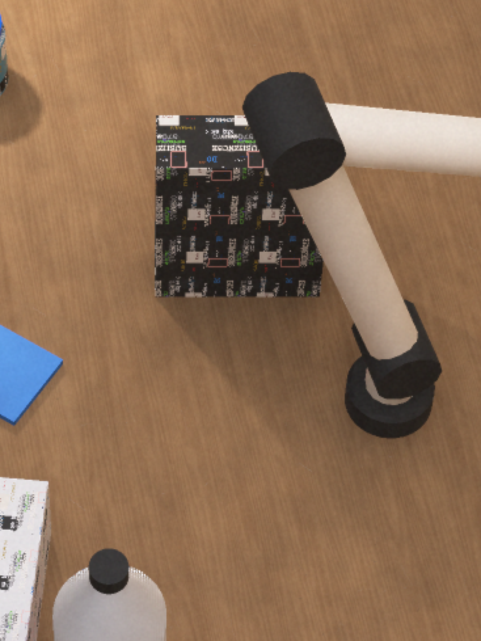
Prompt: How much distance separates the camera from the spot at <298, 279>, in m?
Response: 2.32

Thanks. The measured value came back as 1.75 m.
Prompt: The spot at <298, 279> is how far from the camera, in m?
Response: 1.75

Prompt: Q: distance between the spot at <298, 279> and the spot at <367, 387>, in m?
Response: 0.1

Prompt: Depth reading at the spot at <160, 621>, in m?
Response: 1.42

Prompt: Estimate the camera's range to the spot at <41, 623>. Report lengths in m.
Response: 1.62

